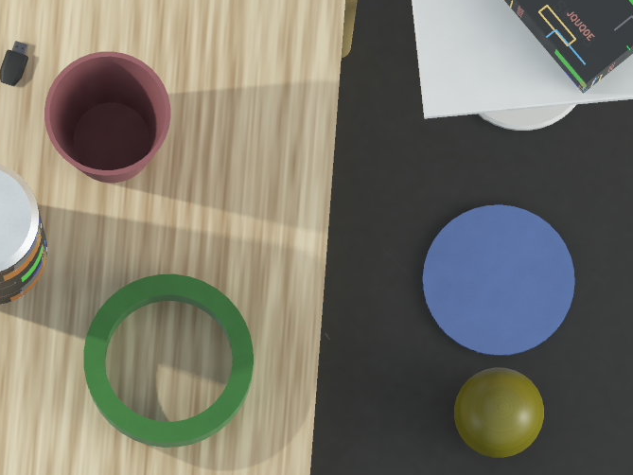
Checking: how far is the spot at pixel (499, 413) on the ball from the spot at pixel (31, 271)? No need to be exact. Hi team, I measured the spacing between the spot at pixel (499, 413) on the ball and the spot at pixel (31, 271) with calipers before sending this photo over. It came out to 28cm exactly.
From what you told me, 28cm.
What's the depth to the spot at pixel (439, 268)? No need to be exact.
Depth: 221cm.
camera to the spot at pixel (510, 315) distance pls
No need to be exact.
221cm.
